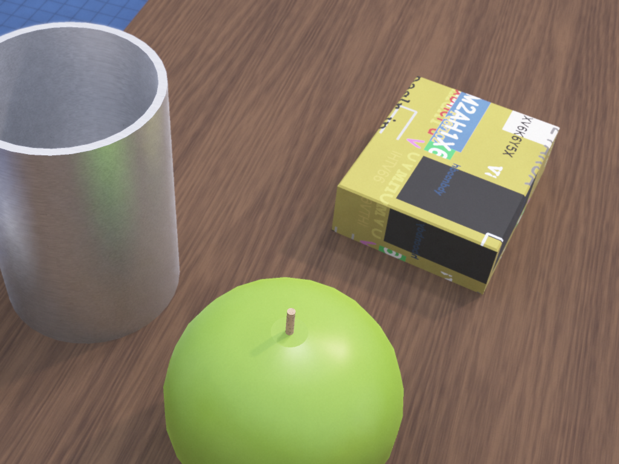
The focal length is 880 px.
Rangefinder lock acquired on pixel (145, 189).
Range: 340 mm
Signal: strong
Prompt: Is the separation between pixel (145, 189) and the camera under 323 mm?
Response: No

